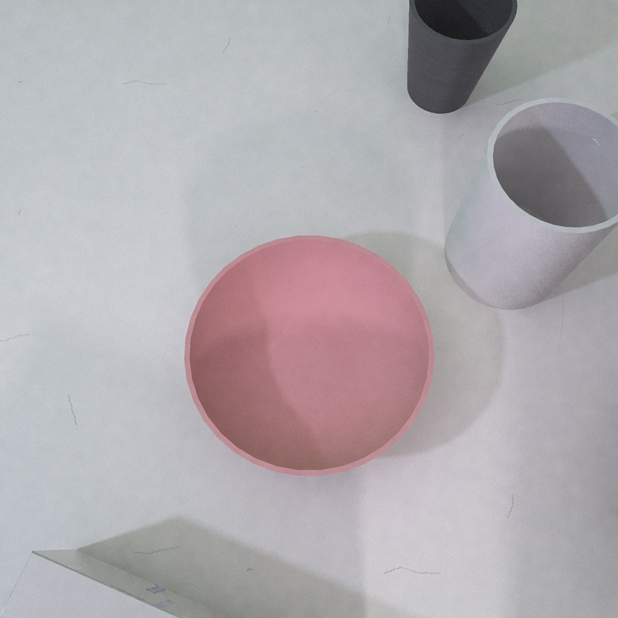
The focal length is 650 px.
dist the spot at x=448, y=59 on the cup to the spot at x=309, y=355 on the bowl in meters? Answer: 0.205
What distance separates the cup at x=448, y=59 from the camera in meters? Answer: 0.407
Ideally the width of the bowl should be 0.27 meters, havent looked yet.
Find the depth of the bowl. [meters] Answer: 0.405
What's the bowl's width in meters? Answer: 0.139
